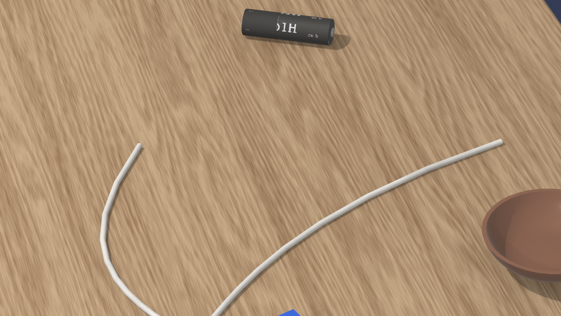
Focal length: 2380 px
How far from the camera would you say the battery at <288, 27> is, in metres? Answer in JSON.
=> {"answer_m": 1.84}
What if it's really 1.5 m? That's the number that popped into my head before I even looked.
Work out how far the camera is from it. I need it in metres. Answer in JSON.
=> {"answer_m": 1.84}
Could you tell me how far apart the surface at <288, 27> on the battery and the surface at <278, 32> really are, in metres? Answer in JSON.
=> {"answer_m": 0.01}
